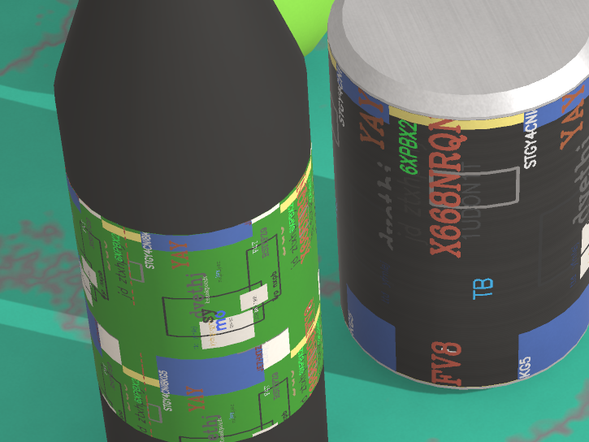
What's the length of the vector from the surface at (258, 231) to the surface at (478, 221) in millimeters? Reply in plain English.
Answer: 81 millimeters
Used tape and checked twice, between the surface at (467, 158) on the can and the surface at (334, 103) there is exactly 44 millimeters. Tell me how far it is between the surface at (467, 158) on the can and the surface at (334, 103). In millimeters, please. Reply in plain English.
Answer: I'll go with the given 44 millimeters.
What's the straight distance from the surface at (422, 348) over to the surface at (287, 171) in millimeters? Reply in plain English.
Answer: 115 millimeters
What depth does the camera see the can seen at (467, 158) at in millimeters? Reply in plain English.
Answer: The depth is 621 millimeters.
